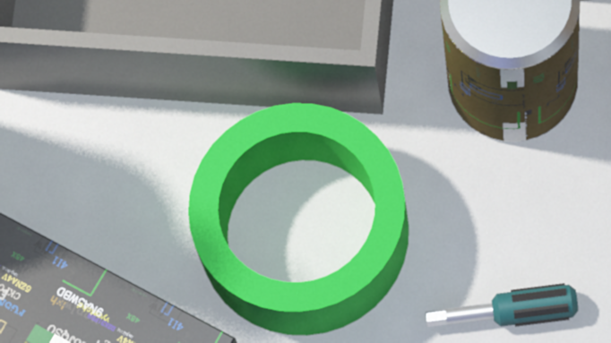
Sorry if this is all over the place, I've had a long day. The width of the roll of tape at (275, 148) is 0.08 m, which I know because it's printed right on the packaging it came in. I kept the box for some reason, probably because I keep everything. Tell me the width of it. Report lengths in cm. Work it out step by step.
Real size: about 8.0 cm (as stated)
No estimate is needed, so the answer is 8.0 cm.
